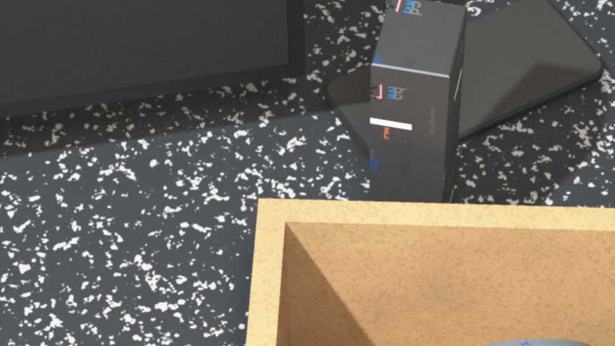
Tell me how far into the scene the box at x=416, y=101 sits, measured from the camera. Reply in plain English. I'd say 33 in.
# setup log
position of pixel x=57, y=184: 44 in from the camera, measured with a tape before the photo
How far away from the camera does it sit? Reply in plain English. According to the information above, 44 in.
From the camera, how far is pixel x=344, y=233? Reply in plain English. The camera is 37 in from pixel x=344, y=233.
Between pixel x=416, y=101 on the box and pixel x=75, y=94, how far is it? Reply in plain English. 8 in
